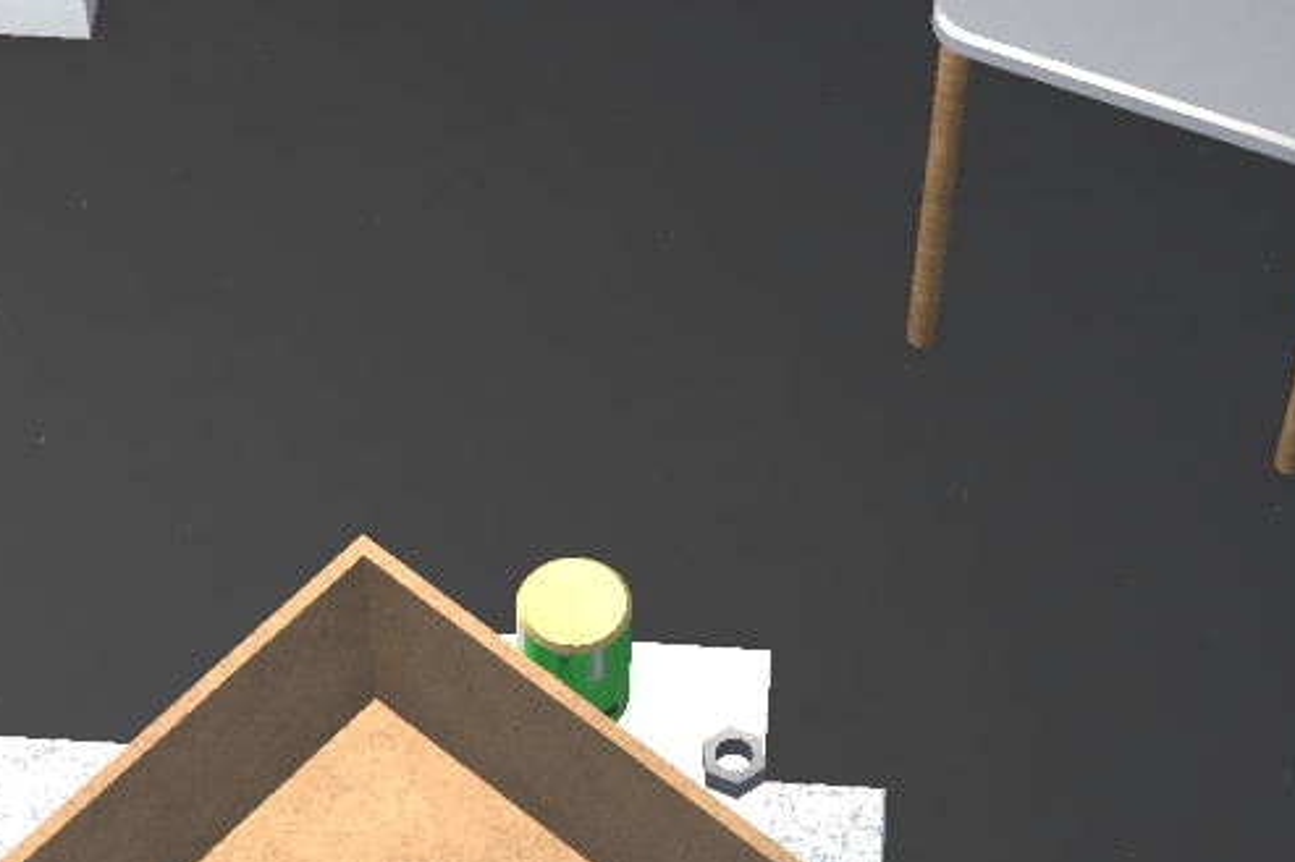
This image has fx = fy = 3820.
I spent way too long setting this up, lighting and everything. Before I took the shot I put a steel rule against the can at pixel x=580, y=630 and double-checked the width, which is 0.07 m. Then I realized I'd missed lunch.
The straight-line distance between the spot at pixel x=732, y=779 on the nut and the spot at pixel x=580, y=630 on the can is 0.14 m.
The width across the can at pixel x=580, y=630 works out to 0.07 m.
